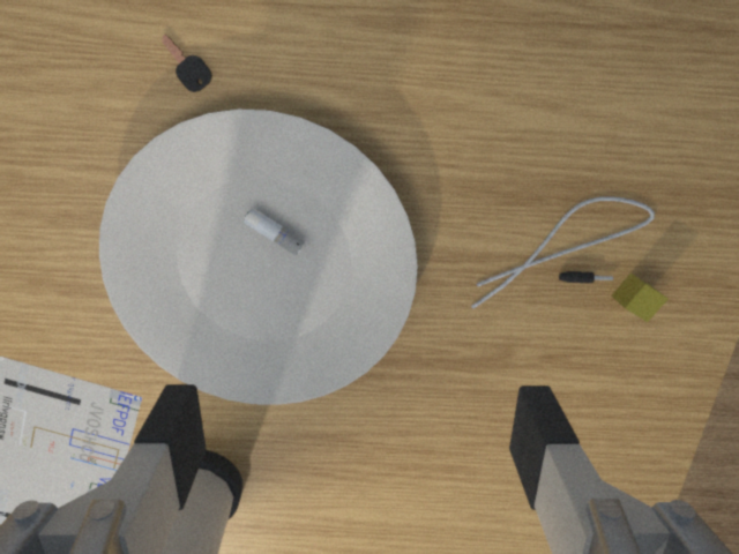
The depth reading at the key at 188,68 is 380 millimeters.
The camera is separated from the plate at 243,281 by 443 millimeters.
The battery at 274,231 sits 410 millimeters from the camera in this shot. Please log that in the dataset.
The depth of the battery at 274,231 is 410 millimeters.
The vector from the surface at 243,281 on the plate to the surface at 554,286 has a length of 270 millimeters.
